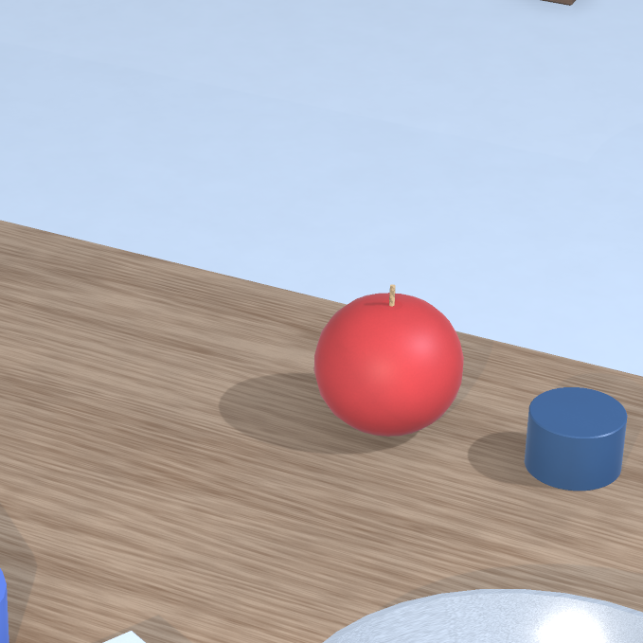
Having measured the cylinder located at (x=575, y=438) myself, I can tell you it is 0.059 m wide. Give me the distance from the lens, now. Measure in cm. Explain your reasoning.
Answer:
True span = 5.9 cm, as given
Opposite edges: (526, 434), (623, 443)
Span in the image = √((623 − 526)² + (443 − 434)²) = 97 px
Focal length ≈ 2480 px
Distance = focal length × true span / span in the image = 2480 × 5.9 / 97 = 150.8 cm
